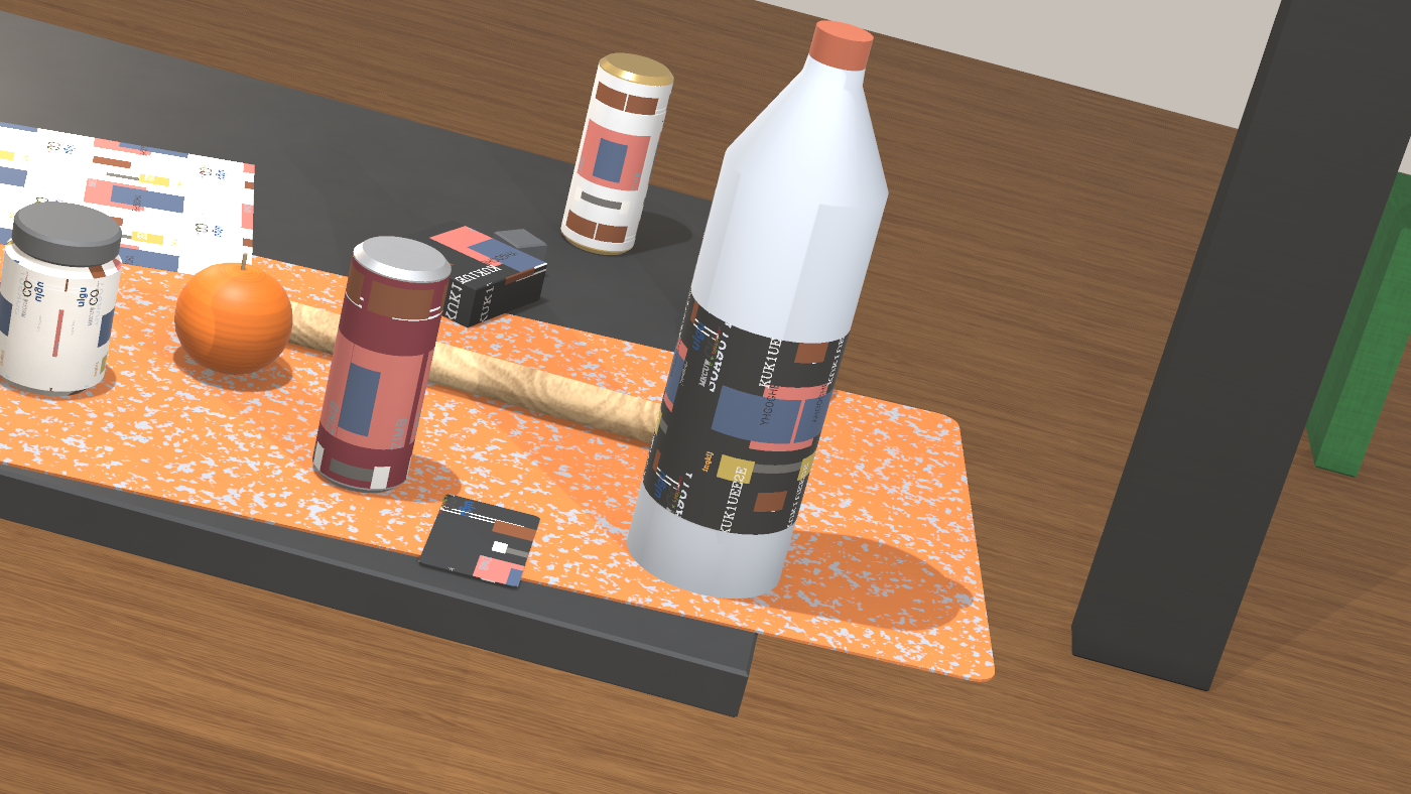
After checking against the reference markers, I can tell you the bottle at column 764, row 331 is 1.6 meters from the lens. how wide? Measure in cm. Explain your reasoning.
Depth ~ 160.0 cm, as given
Endpoints: (692, 286), (849, 330)
Size in pixels = sqrt((849 - 692)**2 + (330 - 286)**2) = 163 px
Focal length ~ 2660 px
True size = depth * size in pixels / focal length = 160.0 * 163 / 2660 = 9.8 cm
